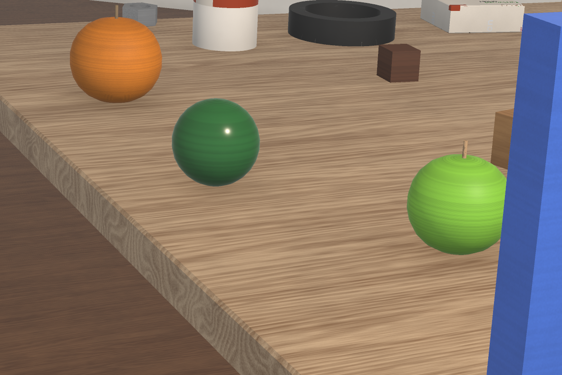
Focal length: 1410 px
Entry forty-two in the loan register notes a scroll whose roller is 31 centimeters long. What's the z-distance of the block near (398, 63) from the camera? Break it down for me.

True size ~ 3.7 cm
Edges: (377, 61), (419, 64)
Size in the image = sqrt((419 - 377)**2 + (64 - 61)**2) = 42 px
Depth = focal length * true size / size in the image = 1410 * 3.7 / 42 = 124.2 cm
